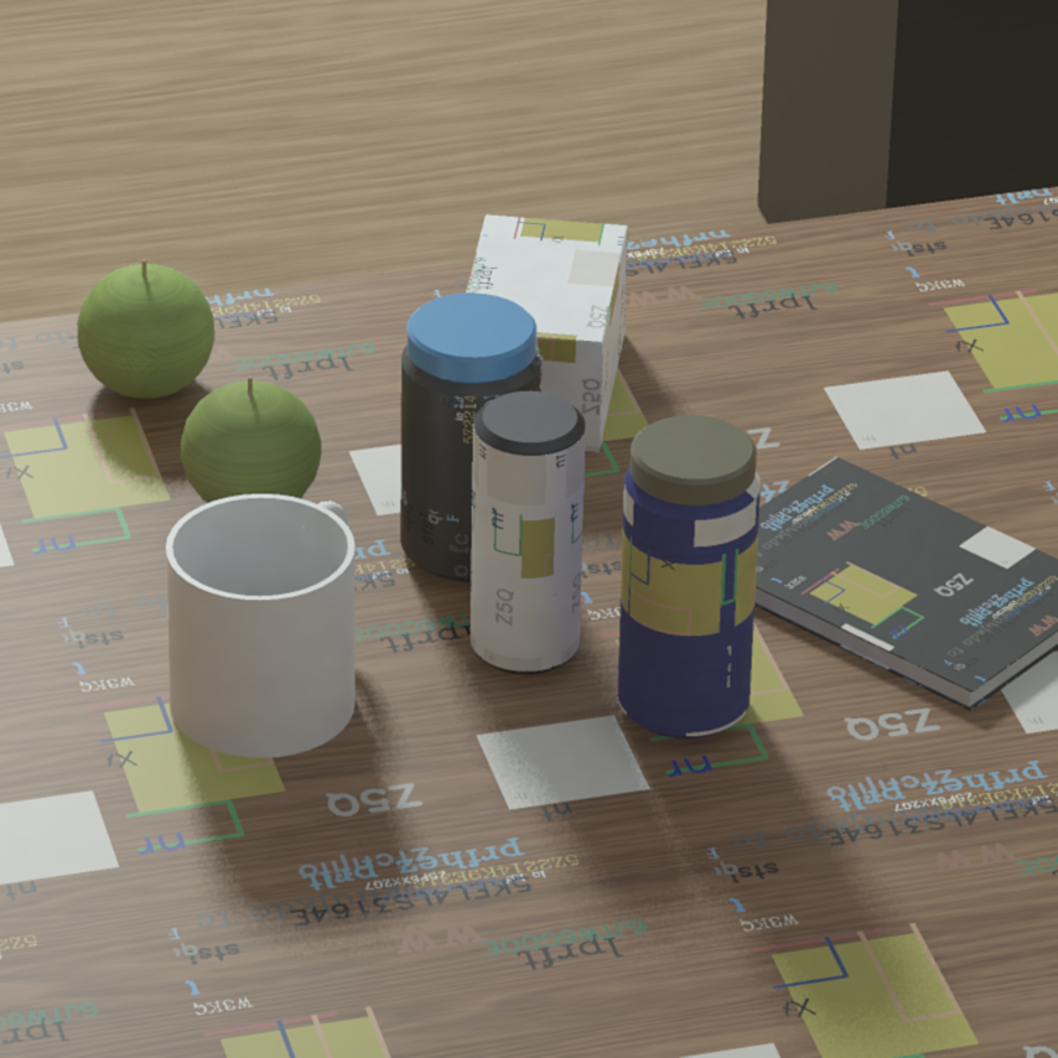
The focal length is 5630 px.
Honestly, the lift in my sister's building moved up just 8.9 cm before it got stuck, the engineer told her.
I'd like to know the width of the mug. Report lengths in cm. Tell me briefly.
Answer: 9 cm wide.
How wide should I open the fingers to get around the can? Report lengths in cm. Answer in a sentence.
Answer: I'd estimate 5 cm.
